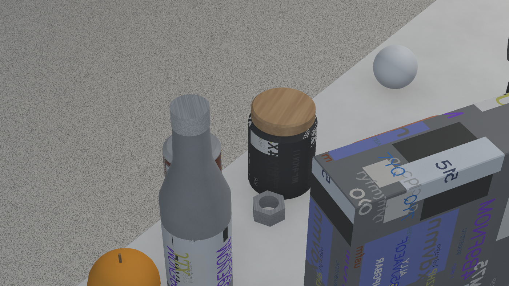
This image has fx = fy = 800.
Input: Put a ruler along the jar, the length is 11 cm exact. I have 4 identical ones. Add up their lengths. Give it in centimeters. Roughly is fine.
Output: Going by the figure you gave, it's 44 cm.
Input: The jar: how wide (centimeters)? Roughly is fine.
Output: 7 cm wide.
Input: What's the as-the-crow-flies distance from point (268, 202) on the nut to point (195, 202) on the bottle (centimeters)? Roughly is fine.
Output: Straight line: 22 cm.
